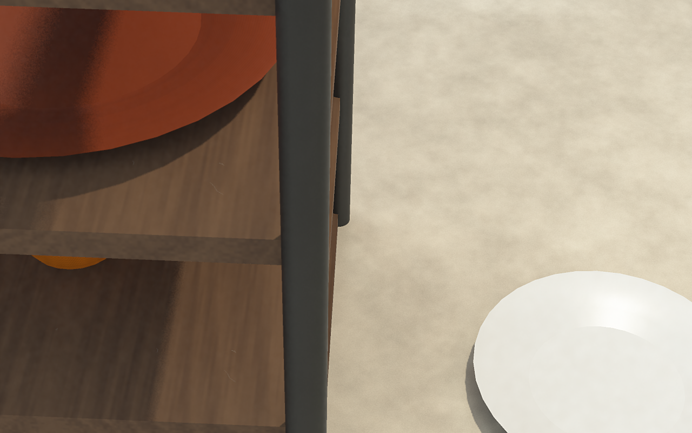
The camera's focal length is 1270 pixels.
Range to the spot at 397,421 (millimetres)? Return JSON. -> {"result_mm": 1025}
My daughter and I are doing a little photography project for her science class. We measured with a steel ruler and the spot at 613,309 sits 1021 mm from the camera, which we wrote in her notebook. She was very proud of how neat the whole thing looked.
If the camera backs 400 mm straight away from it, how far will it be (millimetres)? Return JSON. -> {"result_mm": 1421}
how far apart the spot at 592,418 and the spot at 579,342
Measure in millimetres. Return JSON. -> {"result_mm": 75}
